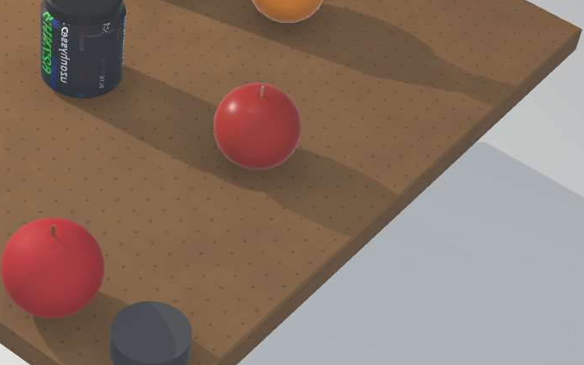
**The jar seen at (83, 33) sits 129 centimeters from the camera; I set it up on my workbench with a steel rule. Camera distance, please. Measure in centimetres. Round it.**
129

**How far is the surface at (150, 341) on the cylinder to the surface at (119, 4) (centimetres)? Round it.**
33

